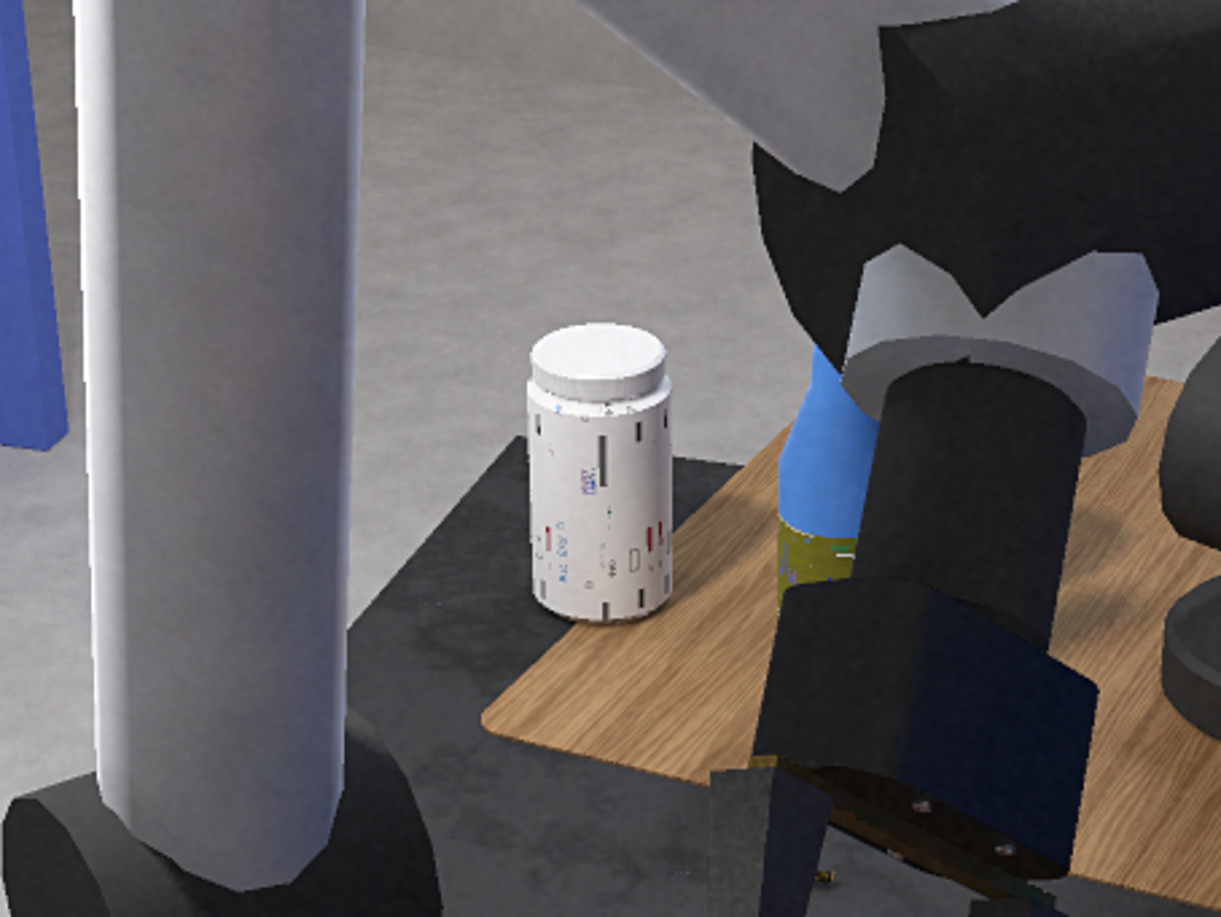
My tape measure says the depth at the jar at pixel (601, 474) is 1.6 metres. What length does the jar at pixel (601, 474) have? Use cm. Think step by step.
Depth ~ 160.0 cm, as given
Edge pixels: (599, 326), (599, 622)
Size in pixels = 622 - 326 = 296 px
Focal length ~ 3210 px
Physical size = depth * size in pixels / focal length = 160.0 * 296 / 3210 = 14.8 cm
